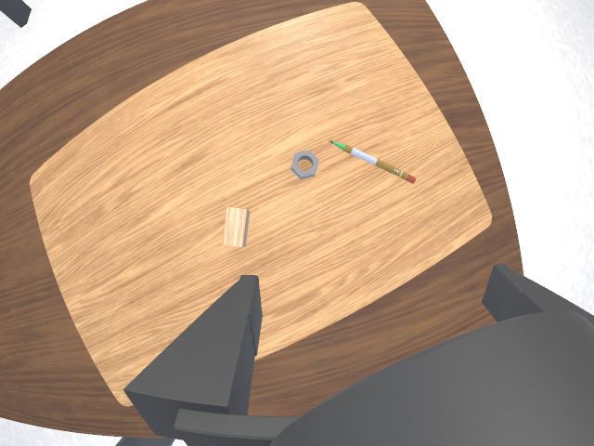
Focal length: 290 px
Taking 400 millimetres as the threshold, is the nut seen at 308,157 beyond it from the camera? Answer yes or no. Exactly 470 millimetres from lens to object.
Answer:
Yes.
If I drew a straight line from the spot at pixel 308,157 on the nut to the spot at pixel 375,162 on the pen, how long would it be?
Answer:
It comes to 116 millimetres.
